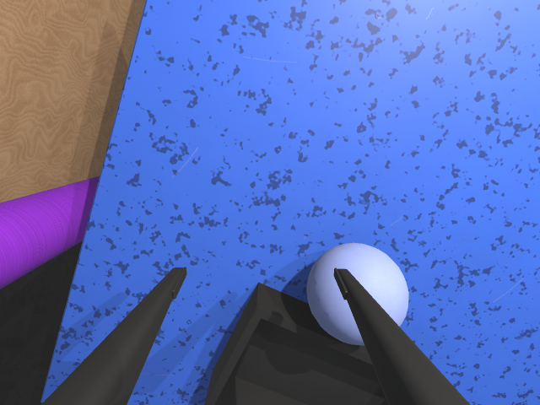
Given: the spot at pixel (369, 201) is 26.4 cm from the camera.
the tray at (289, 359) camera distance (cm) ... 30.2
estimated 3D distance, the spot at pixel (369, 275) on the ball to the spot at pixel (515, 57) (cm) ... 21.3
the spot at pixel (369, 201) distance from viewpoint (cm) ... 26.4
